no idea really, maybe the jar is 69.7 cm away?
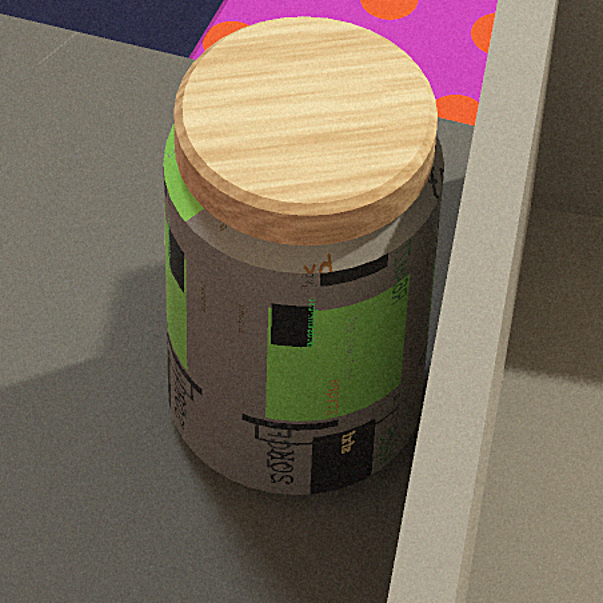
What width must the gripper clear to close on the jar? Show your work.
Depth ≈ 70.8 cm
Edges: (166, 258), (436, 252)
Size in the image = √((436 - 166)² + (258 - 252)²) = 270 px
Focal length ≈ 2930 px
Actual size = depth × size in the image / focal length = 70.8 × 270 / 2930 = 6.5 cm
